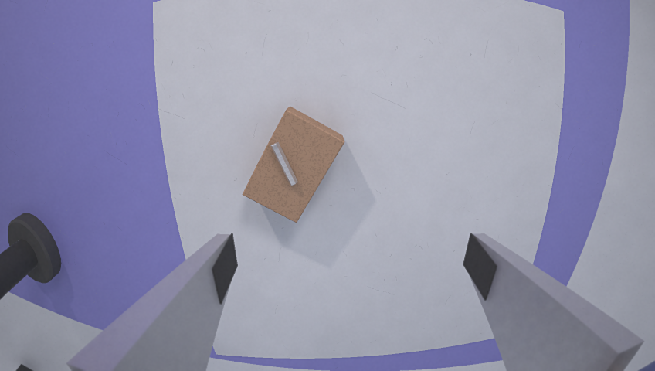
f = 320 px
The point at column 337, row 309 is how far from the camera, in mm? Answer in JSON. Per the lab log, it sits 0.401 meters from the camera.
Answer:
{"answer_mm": 401}
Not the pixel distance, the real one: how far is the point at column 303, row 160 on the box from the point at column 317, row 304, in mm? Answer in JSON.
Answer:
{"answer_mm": 209}
